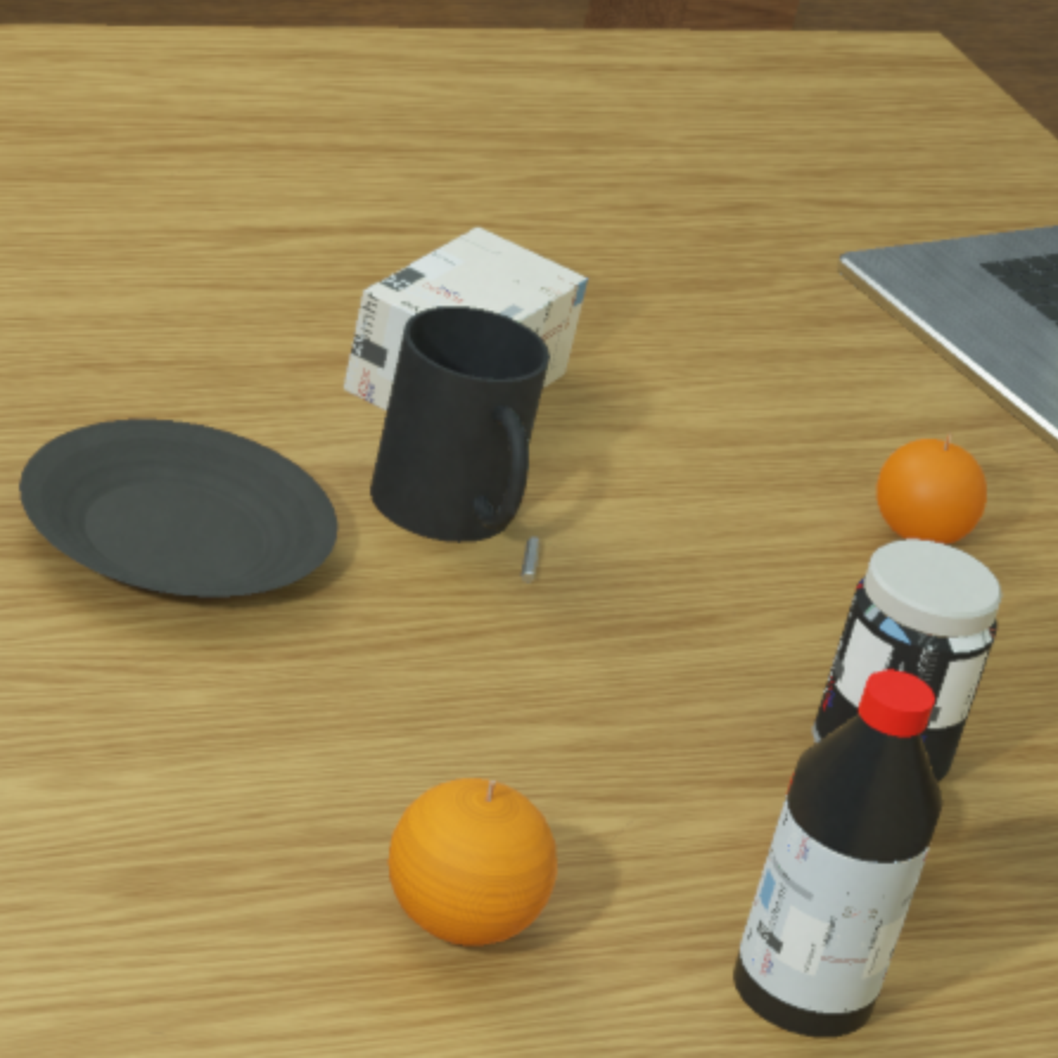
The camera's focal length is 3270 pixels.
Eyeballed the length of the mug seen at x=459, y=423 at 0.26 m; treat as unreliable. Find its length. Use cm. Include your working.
Depth ≈ 175.7 cm
Edges: (436, 539), (485, 310)
Span in pixels = √((485 - 436)² + (539 - 310)²) = 234 px
Physical span = depth × span in pixels / focal length = 175.7 × 234 / 3270 = 12.6 cm
